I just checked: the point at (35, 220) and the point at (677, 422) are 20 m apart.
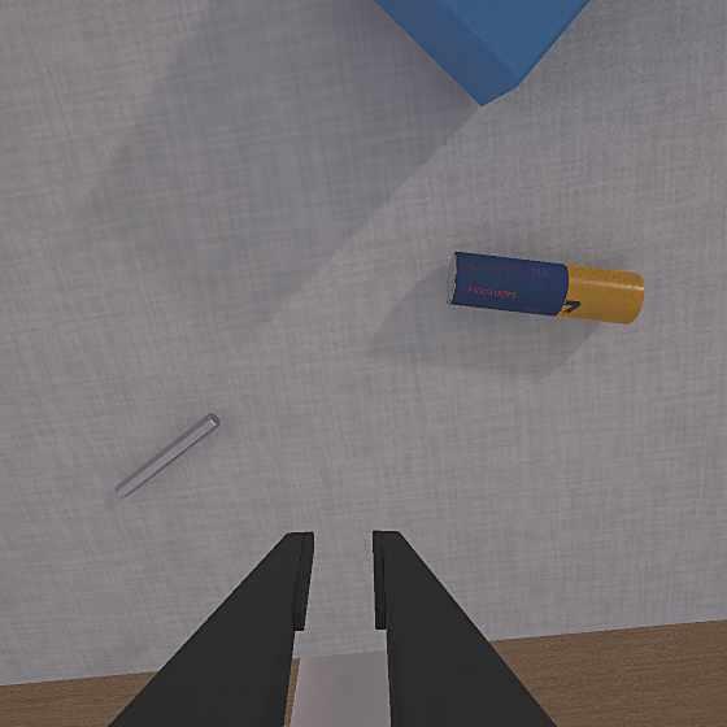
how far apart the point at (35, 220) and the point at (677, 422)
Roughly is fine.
It looks closer to 20 centimeters, so I'd double-check that 20 m.
